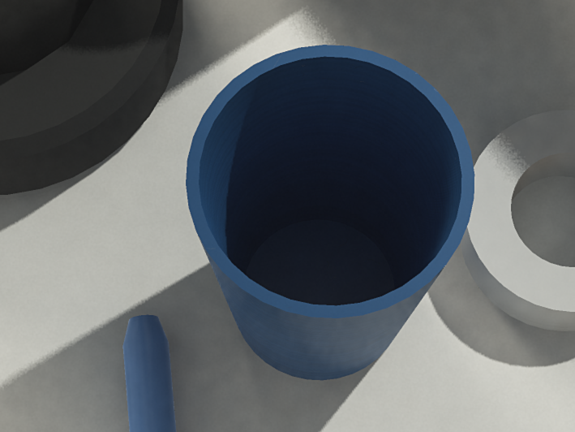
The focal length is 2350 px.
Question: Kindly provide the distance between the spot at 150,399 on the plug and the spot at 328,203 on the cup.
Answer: 0.071 meters.

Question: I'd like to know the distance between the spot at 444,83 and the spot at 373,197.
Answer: 0.056 meters.

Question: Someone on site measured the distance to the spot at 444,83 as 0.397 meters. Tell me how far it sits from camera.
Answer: 0.397 meters.

